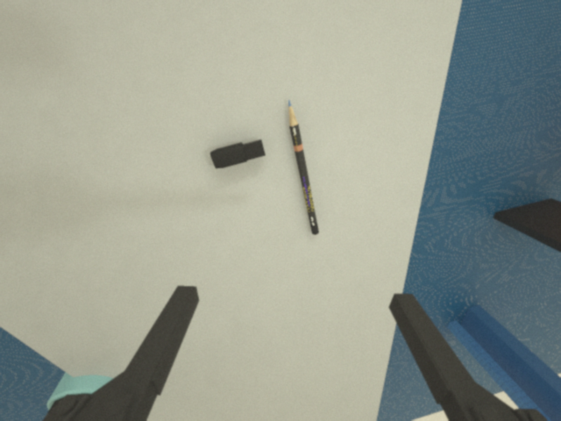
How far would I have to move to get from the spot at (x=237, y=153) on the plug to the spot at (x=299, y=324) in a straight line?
11.4 in.
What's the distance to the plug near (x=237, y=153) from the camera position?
7.2 in.
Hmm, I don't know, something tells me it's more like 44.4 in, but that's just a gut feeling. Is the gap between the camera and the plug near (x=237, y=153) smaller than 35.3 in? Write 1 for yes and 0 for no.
1
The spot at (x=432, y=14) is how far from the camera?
6.8 in.
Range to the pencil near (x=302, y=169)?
8.2 in.
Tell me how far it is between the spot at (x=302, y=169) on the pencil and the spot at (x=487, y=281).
88.2 in.
